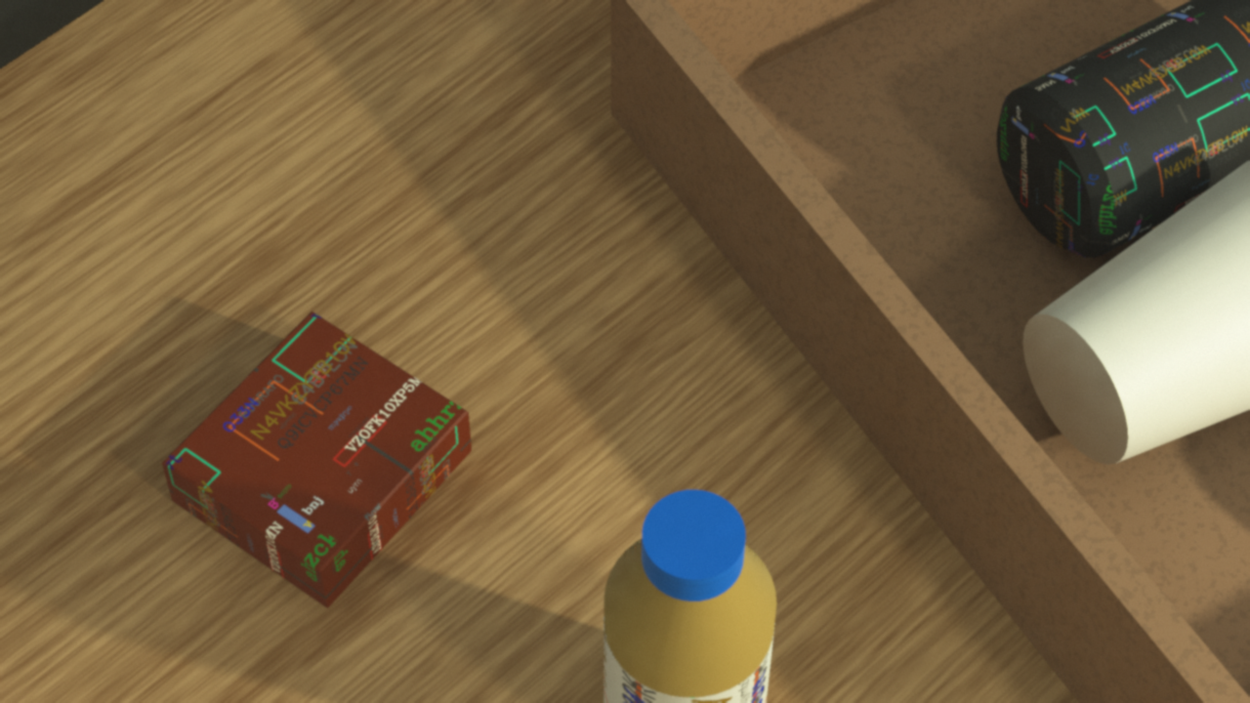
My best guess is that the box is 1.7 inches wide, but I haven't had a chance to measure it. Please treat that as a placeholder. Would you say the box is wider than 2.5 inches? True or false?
true
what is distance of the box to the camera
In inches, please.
The box is at a depth of 35.2 inches.
